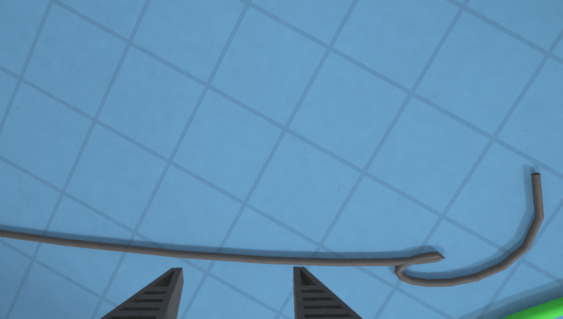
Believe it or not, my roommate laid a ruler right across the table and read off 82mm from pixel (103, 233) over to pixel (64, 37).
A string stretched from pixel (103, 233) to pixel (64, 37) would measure 82mm.
